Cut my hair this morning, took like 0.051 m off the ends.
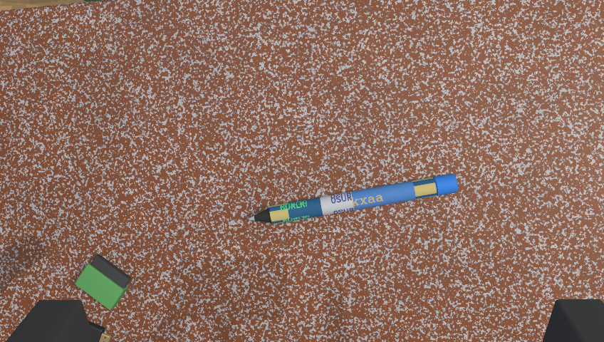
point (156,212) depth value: 0.348 m
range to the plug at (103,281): 0.343 m
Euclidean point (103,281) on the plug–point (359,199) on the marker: 0.198 m
